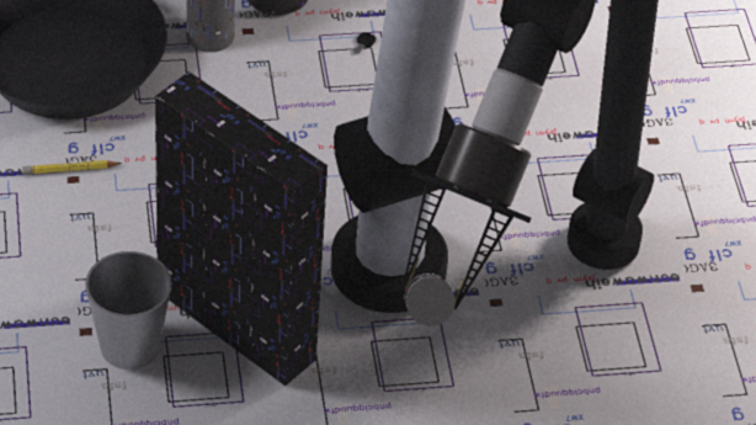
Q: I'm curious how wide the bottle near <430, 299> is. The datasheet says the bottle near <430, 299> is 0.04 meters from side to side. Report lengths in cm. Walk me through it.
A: True size ≈ 4.0 cm (as stated)
No estimate is needed, so the answer is 4.0 cm.
